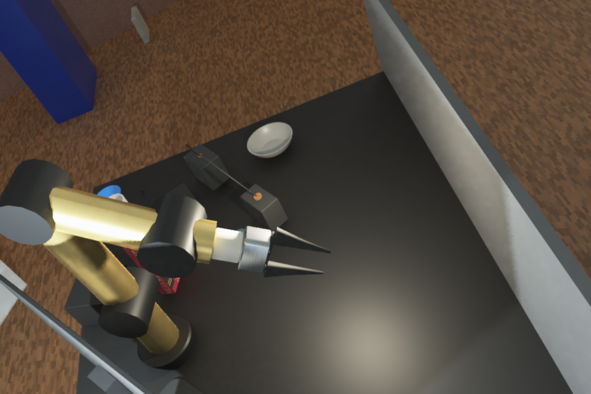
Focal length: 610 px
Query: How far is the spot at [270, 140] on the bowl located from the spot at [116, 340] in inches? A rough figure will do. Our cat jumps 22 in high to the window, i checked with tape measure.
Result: 27 in.
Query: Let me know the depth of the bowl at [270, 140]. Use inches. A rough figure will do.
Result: 69 in.
